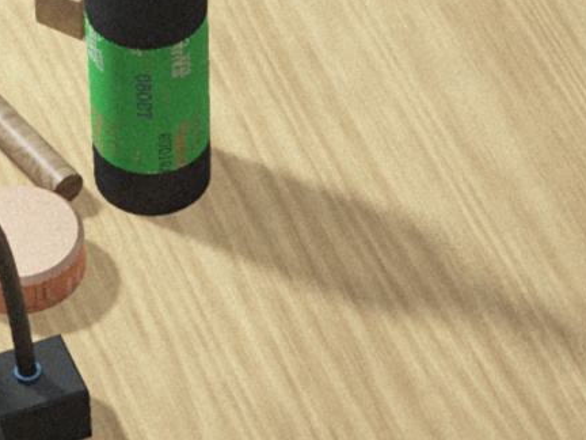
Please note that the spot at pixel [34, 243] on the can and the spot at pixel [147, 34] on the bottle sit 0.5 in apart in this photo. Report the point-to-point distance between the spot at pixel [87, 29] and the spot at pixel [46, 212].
0.4 feet
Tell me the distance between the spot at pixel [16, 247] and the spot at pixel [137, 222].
0.3 feet
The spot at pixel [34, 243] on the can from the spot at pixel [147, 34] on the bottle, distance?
I think there's been a mix-up: it looks like 0.5 feet, not 0.5 in.
